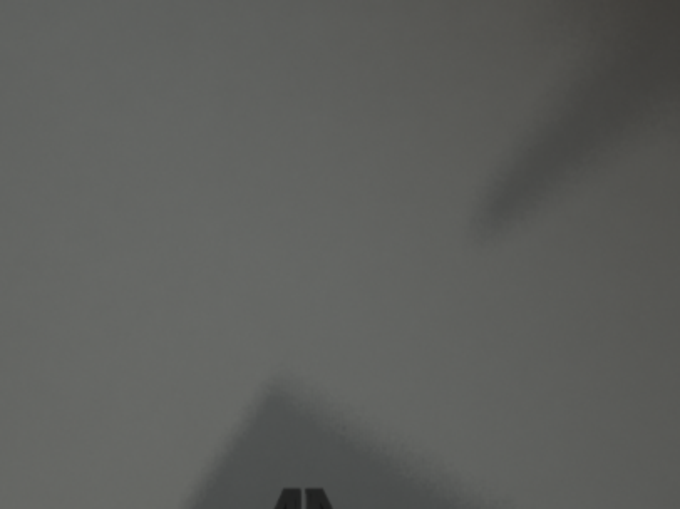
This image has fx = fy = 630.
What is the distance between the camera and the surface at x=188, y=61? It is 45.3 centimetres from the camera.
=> 45.3 centimetres.
